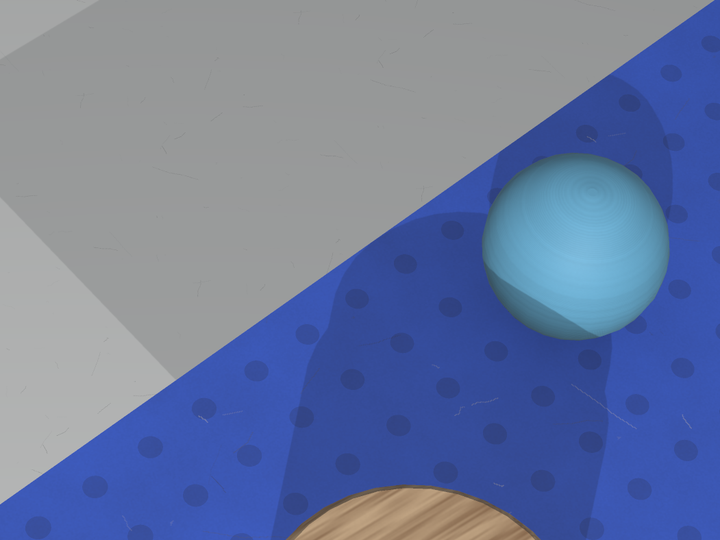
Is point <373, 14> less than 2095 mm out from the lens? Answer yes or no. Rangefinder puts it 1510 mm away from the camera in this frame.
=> yes
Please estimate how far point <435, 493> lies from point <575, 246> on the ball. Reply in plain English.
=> I get 133 mm.
